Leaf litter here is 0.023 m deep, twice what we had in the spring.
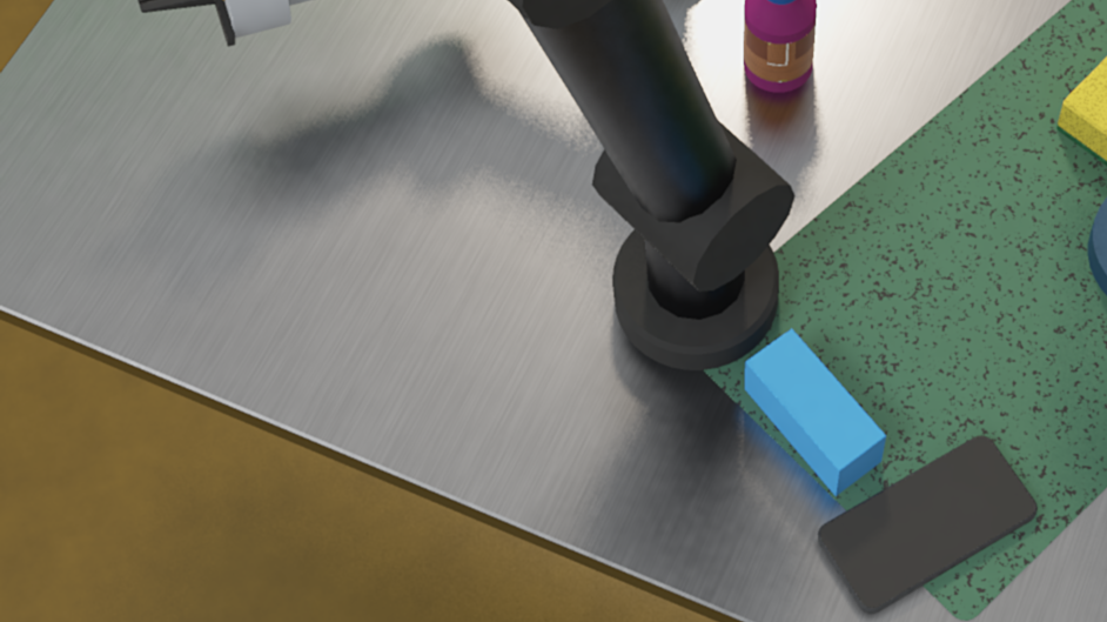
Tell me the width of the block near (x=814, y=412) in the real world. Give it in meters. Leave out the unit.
0.05

